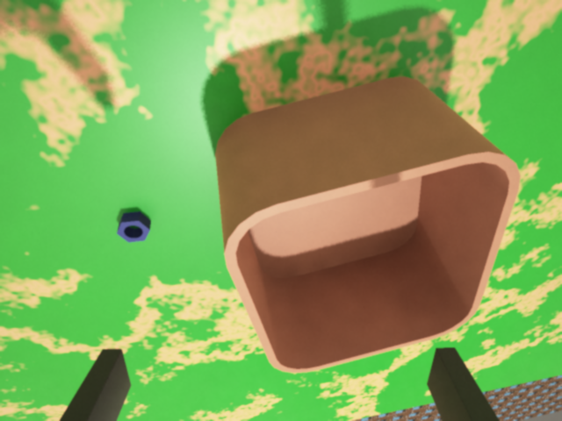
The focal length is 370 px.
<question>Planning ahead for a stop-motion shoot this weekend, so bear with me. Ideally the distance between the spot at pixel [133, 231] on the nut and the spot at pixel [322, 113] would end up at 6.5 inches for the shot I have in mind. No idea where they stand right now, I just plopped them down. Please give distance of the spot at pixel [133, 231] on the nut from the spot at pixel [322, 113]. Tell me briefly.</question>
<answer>Just about 5.1 inches.</answer>
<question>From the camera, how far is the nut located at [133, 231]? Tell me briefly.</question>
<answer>Approximately 8.7 inches.</answer>
